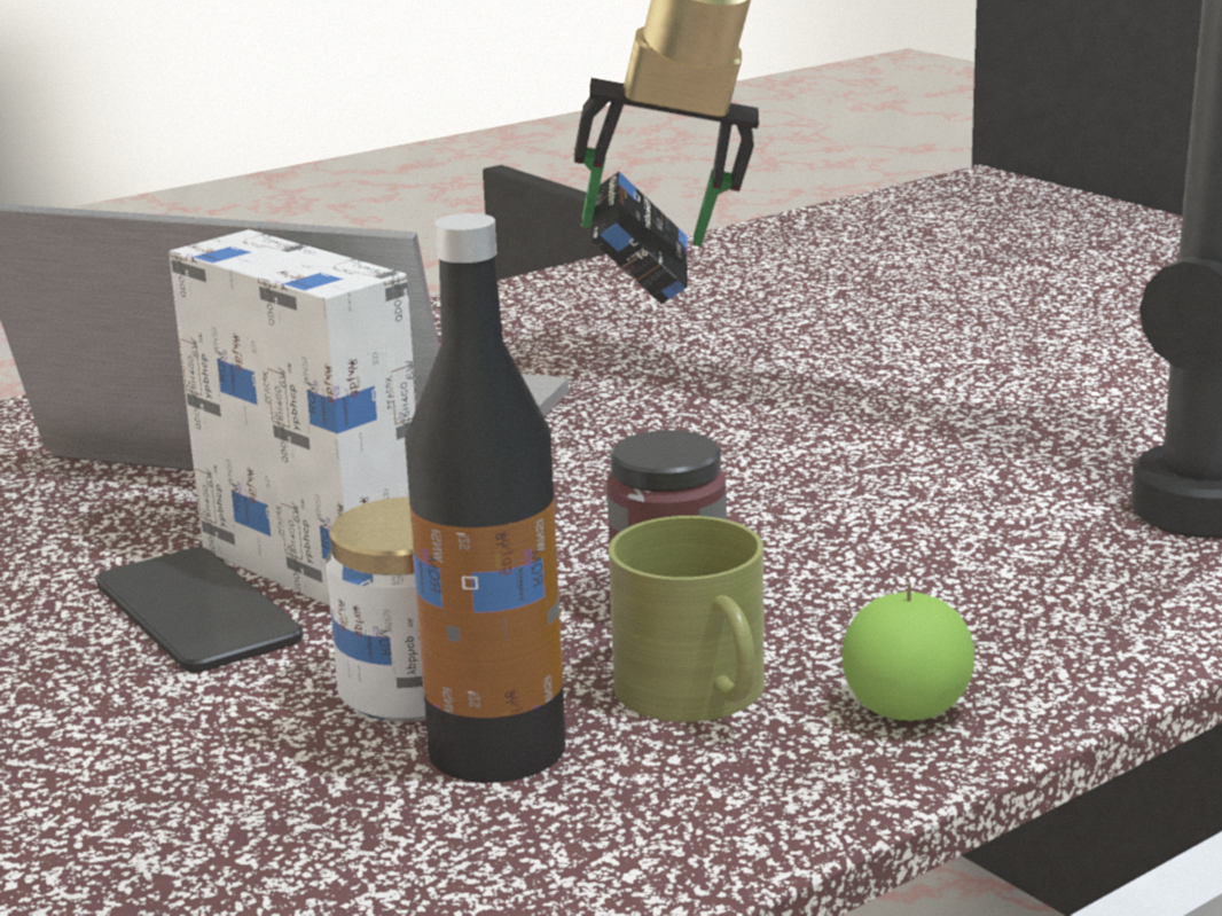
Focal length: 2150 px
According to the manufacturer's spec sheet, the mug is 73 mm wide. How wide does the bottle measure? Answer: 63 mm
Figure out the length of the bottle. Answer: 262 mm
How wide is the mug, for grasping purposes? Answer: 73 mm
